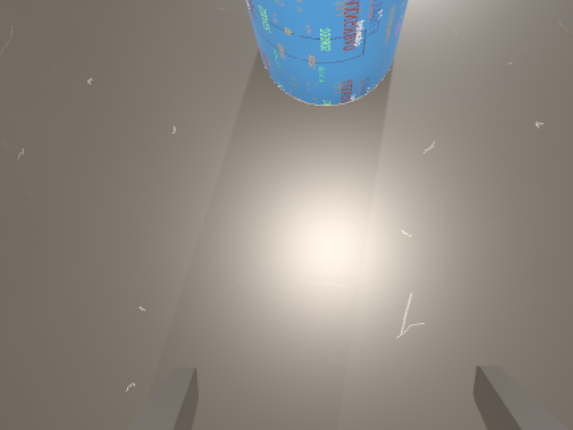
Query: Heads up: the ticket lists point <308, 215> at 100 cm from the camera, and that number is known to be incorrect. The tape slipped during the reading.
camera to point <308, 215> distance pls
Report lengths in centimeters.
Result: 24.3 cm
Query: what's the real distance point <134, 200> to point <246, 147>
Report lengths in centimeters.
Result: 6 cm
